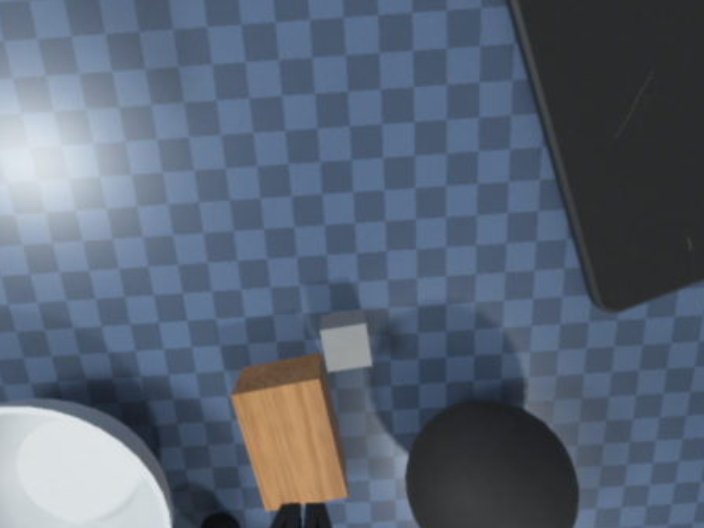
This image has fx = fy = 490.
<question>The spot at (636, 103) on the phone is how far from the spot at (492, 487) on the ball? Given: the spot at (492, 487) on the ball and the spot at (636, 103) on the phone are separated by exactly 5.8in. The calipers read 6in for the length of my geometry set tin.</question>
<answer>5.8in</answer>
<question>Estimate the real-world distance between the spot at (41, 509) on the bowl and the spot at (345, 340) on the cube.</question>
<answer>approximately 6.7in</answer>
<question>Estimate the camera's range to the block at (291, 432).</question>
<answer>approximately 7.5in</answer>
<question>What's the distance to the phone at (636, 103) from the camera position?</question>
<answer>approximately 7.3in</answer>
